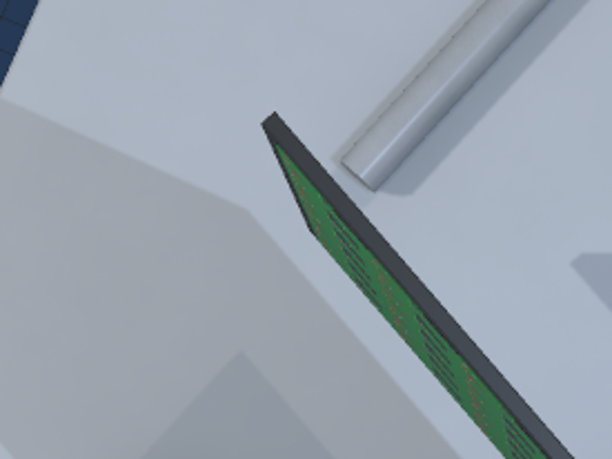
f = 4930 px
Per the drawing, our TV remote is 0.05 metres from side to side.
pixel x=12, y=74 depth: 2.58 metres
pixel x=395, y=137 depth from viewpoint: 2.54 metres
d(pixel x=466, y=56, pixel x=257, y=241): 0.15 metres
